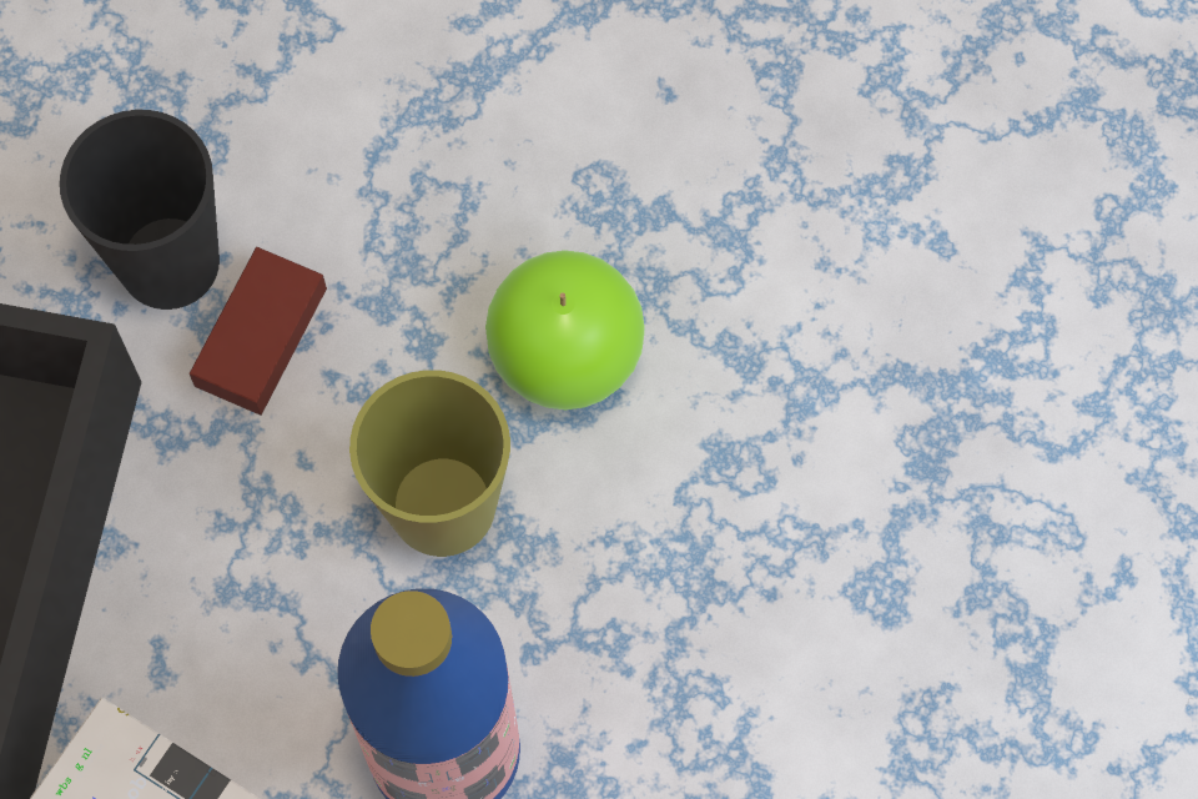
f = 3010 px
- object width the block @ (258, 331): 4 cm.
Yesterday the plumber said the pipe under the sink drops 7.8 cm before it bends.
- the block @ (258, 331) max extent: 7 cm.
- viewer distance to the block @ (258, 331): 137 cm.
